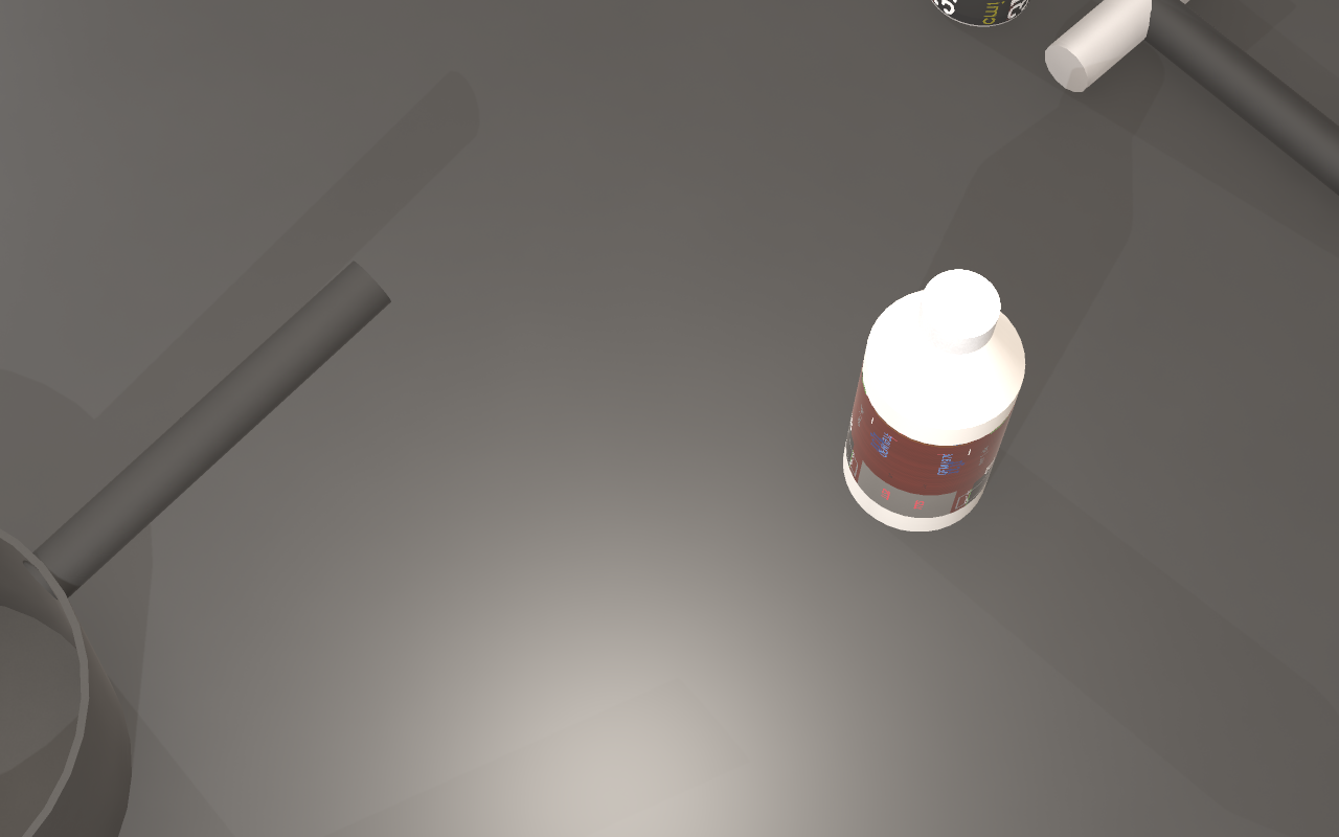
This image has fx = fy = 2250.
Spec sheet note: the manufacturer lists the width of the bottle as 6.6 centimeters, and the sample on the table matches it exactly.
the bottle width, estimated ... 6.6 centimeters.
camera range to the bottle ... 93.7 centimeters.
